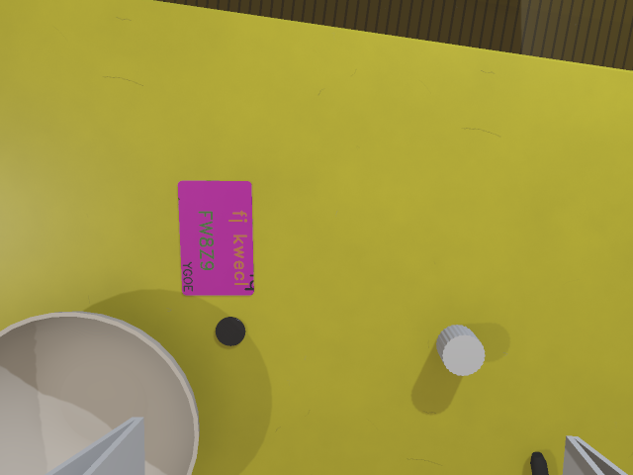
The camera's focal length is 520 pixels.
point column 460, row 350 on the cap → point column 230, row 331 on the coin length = 17.2 cm
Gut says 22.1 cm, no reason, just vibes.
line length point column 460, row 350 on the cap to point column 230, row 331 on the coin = 17.2 cm
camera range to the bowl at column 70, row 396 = 40.8 cm
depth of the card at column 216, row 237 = 38.9 cm
